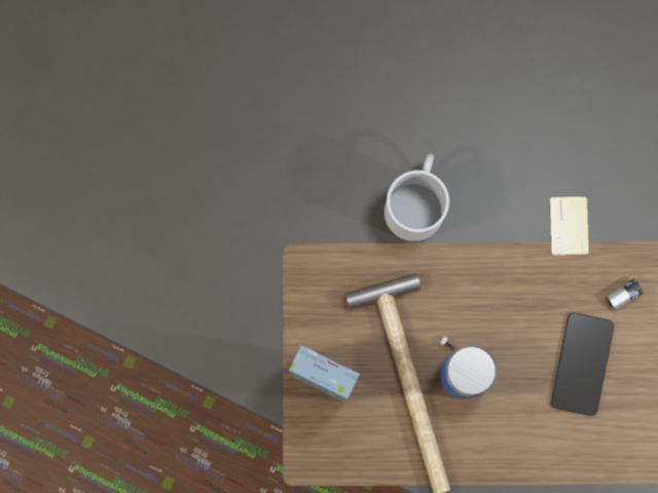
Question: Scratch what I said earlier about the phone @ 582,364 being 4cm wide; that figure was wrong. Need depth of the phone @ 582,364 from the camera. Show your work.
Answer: Actual span ~ 7.0 cm
Opposite edges: (560, 359), (606, 369)
Apparent span = sqrt((606 - 560)**2 + (369 - 359)**2) = 47 px
Focal length ~ 1680 px
Distance = focal length * actual span / apparent span = 1680 * 7.0 / 47 = 250.2 cm
